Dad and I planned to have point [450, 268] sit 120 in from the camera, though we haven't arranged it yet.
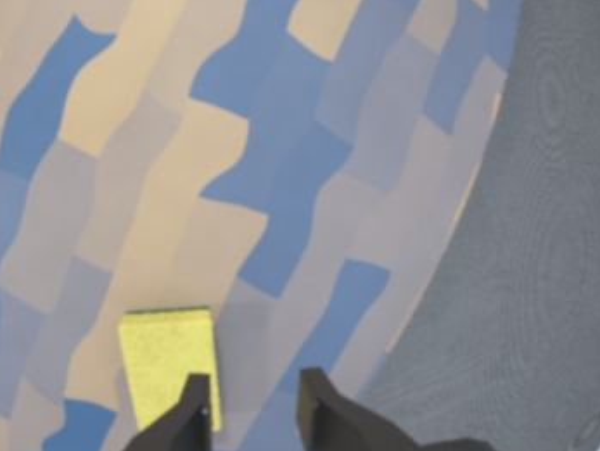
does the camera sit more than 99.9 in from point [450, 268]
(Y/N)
N.
